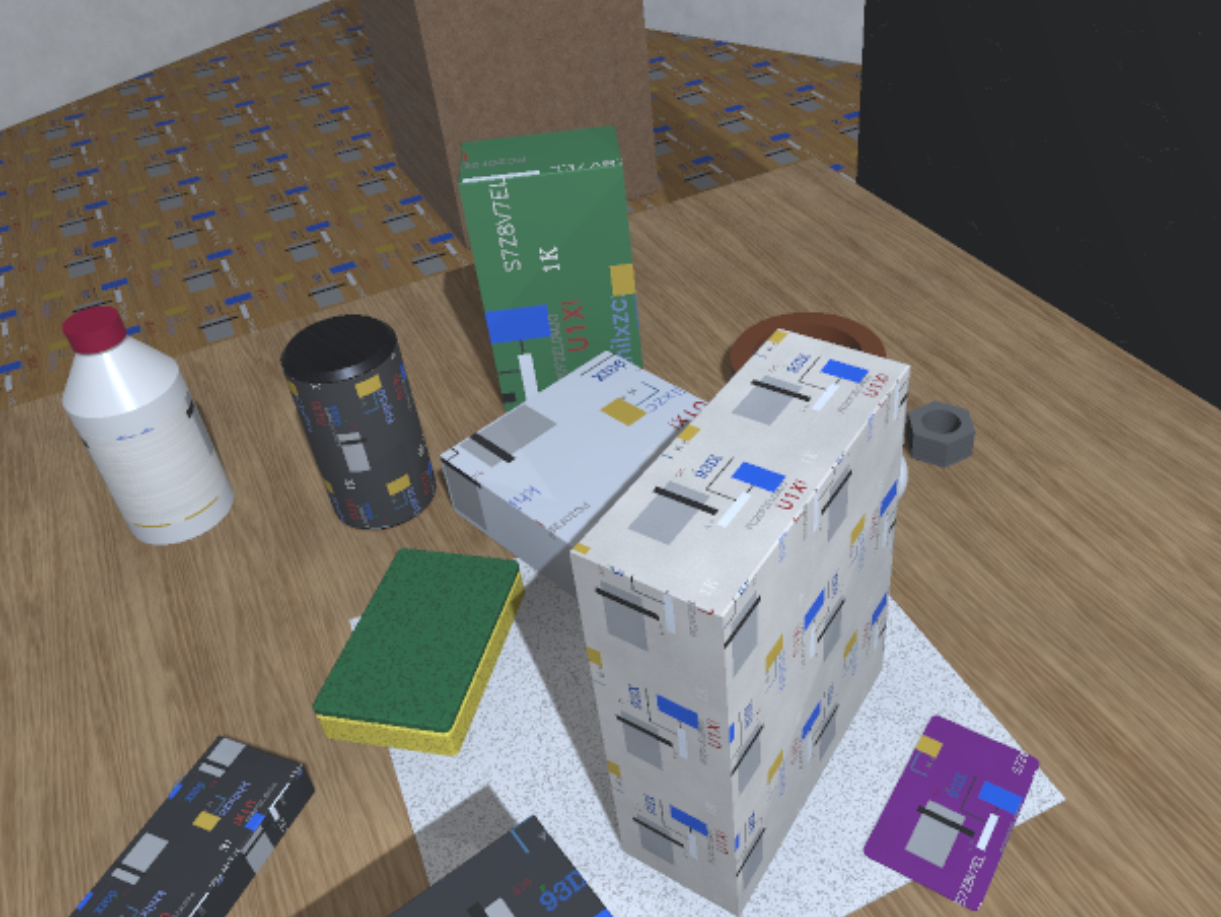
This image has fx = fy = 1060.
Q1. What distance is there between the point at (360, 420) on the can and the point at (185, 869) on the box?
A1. 0.24 m

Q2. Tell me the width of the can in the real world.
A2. 0.06 m

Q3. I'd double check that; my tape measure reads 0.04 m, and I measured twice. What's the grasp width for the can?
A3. 0.04 m

